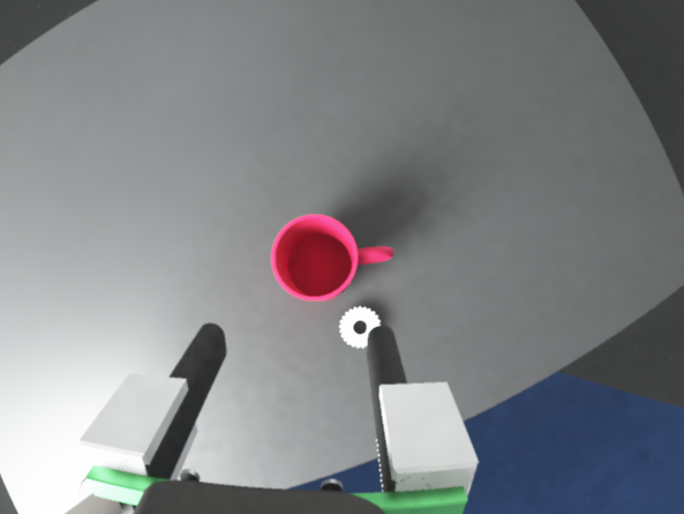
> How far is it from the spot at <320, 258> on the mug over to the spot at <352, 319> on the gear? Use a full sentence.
Measured in 3D, the distance from the spot at <320, 258> on the mug to the spot at <352, 319> on the gear is 73 mm.
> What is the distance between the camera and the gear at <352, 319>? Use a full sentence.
The z-distance from the camera to the gear at <352, 319> is 417 mm.
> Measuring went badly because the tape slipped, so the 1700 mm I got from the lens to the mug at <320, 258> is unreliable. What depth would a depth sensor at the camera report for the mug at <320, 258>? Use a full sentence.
Seen from the camera, the mug at <320, 258> lies at a depth of 431 mm.
